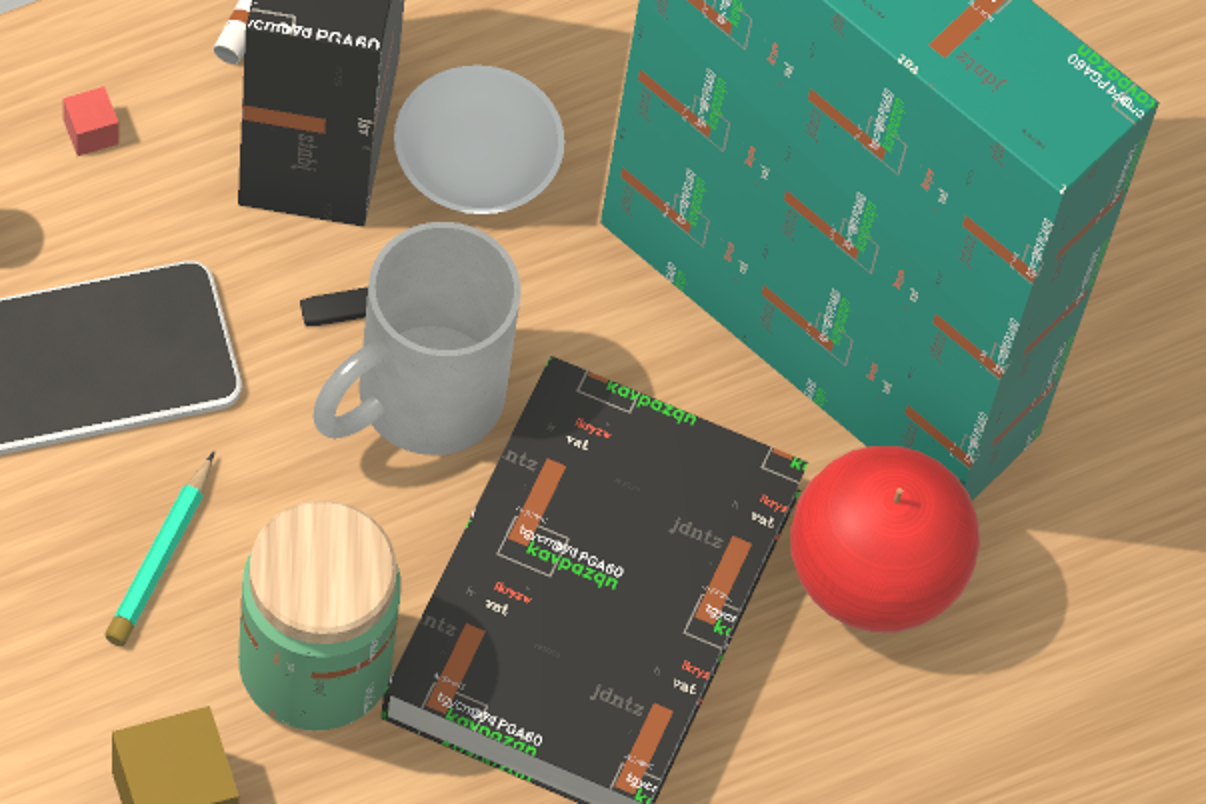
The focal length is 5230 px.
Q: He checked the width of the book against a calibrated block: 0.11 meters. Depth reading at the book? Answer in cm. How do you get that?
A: Actual size = 11.0 cm (as stated)
Opposite edges: (464, 529), (725, 651)
Size in pixels = √((725 - 464)² + (651 - 529)²) = 288 px
Depth = focal length · actual size / size in pixels = 5230 · 11.0 / 288 = 199.8 cm
